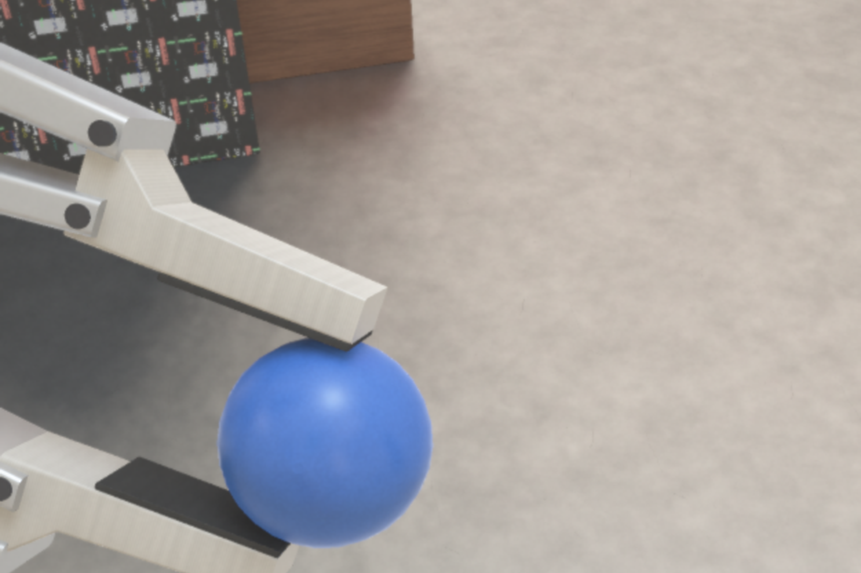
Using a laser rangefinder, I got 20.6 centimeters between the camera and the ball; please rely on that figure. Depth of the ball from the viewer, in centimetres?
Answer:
20.6 centimeters
